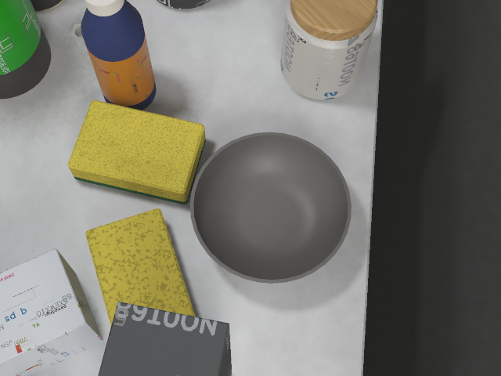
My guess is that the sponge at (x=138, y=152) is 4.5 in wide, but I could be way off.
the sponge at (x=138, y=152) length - 4.3 in
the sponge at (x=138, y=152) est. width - 2.9 in
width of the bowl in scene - 5.3 in
